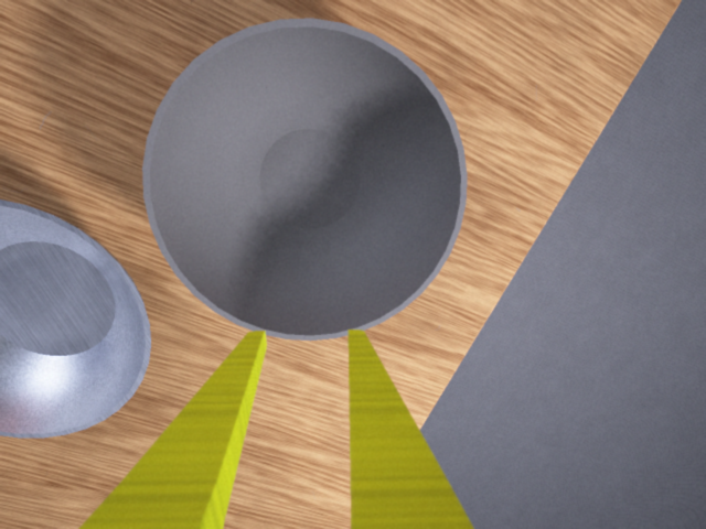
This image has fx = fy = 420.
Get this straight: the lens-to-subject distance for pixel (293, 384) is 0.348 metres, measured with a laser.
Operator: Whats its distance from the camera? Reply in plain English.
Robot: Based on your figure, 0.348 metres.
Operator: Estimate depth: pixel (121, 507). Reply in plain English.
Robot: 0.071 metres.
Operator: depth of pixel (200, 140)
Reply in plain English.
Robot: It's 0.247 metres away.
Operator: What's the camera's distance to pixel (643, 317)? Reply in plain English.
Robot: That's 1.507 metres.
